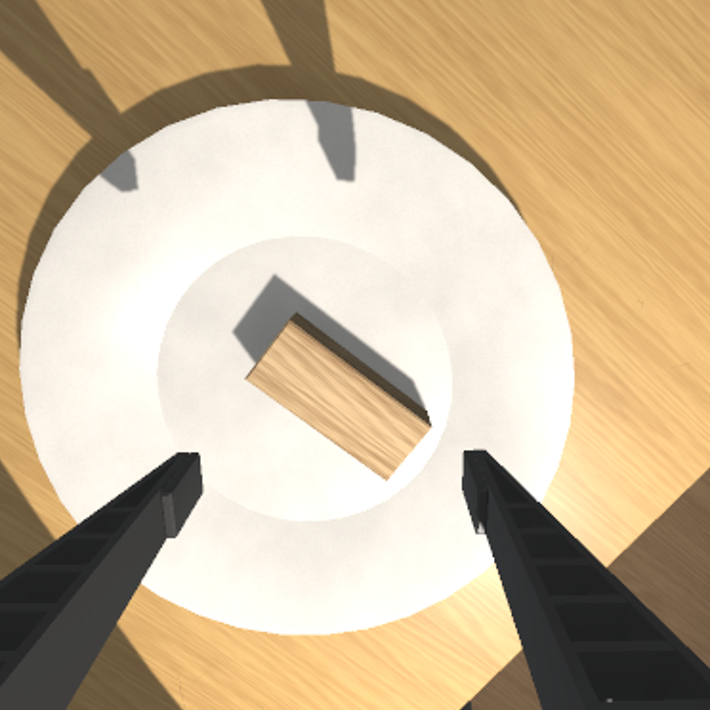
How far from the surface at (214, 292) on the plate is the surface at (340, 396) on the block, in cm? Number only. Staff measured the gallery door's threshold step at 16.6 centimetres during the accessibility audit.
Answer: 6.8
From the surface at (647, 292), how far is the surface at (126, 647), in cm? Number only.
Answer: 29.1
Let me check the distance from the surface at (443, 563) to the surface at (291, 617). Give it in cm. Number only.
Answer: 7.2
